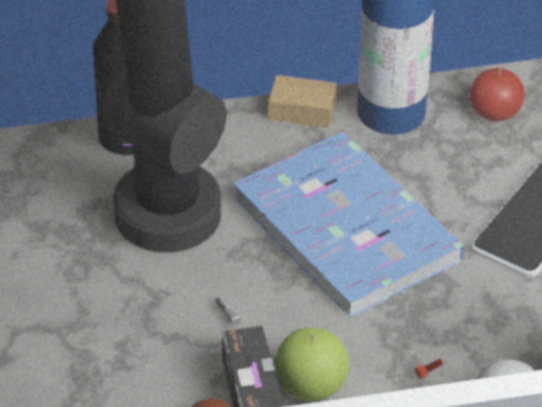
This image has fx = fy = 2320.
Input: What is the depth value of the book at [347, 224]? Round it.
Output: 8 ft
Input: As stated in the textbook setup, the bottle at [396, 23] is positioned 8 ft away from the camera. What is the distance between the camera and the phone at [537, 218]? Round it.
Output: 8 ft
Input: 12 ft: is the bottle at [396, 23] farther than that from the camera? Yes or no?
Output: No
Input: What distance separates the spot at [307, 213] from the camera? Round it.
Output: 8 ft
